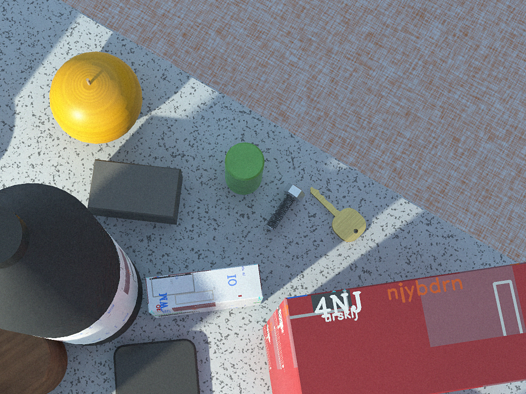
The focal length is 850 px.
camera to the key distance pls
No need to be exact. About 0.73 meters.
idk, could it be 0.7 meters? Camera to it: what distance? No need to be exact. About 0.73 meters.
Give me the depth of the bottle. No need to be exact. About 0.45 meters.
